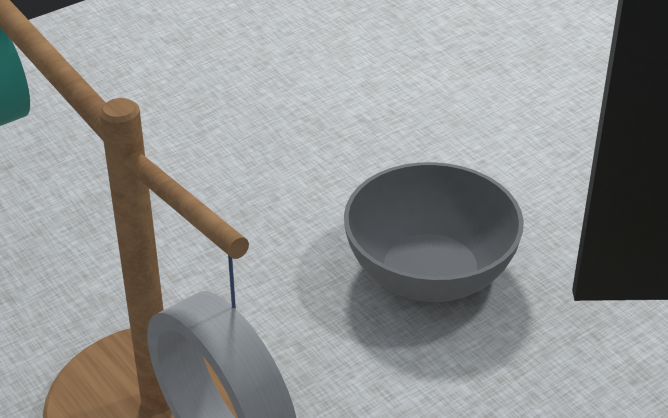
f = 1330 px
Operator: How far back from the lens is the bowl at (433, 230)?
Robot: 89.2 centimetres
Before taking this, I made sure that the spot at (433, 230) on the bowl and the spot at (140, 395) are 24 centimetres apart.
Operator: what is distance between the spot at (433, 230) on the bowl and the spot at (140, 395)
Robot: 24 centimetres
